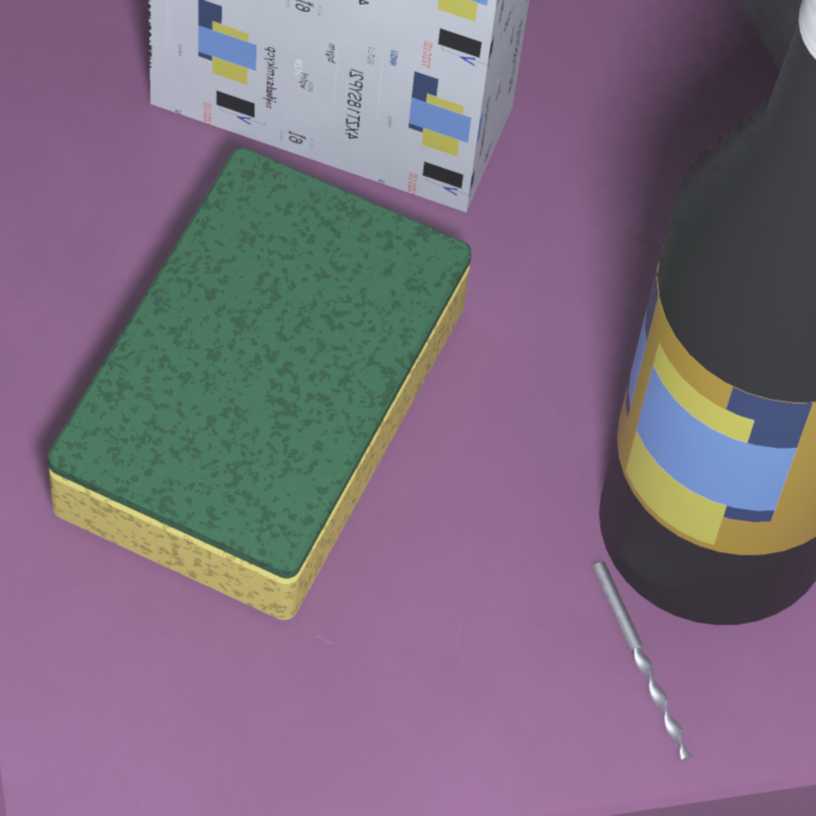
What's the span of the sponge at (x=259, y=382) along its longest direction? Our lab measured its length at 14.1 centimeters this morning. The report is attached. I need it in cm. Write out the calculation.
Actual size ≈ 14.1 cm (as stated)
Answer: 14.1 cm
